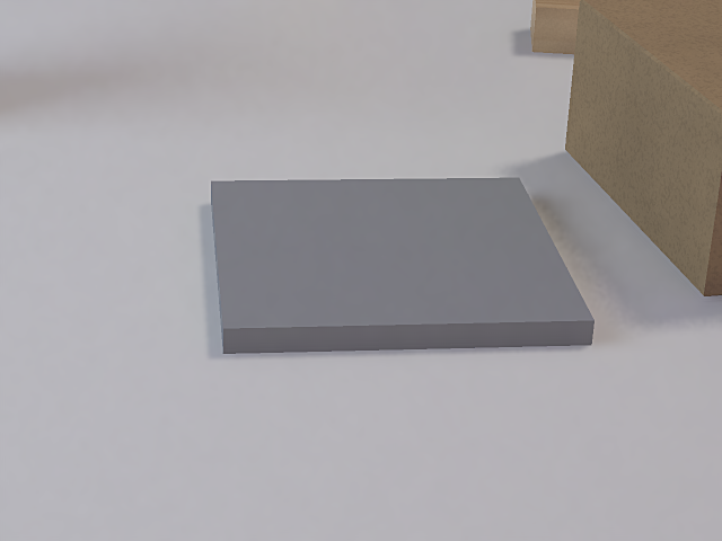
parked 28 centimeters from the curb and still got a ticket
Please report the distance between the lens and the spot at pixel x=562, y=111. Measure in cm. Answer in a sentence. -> Seen from the camera, the spot at pixel x=562, y=111 lies at a depth of 60.5 centimeters.
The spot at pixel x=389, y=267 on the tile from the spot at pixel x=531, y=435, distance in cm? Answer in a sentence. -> From the spot at pixel x=389, y=267 on the tile to the spot at pixel x=531, y=435 it is 8.4 centimeters.
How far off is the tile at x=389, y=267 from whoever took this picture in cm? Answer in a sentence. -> The range from the camera to the tile at x=389, y=267 is 45.9 centimeters.
